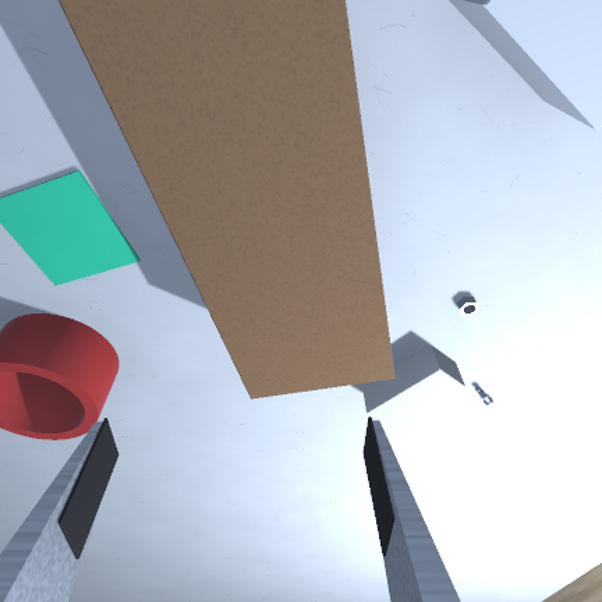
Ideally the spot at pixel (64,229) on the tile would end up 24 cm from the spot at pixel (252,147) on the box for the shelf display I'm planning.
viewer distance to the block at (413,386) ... 33.3 cm
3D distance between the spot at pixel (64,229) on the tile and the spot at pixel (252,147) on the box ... 16.4 cm
